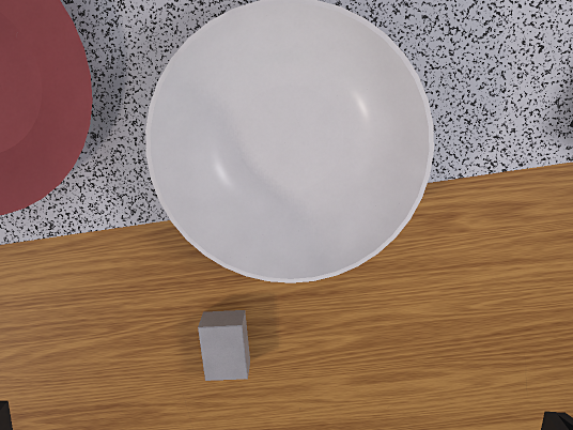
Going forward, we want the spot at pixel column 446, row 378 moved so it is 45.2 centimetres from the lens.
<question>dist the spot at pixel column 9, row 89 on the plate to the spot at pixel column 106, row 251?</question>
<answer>13.6 centimetres</answer>
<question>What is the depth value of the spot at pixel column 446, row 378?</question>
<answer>45.3 centimetres</answer>
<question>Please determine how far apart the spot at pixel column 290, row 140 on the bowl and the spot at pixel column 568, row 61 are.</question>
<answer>19.6 centimetres</answer>
